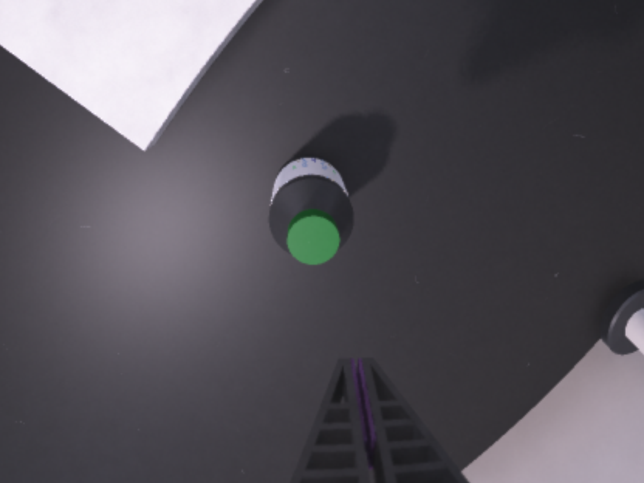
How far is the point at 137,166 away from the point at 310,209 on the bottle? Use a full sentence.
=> As the crow flies, the point at 310,209 on the bottle to the point at 137,166 is 17.5 cm.
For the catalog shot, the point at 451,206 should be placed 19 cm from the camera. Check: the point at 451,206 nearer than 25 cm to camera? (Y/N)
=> N.
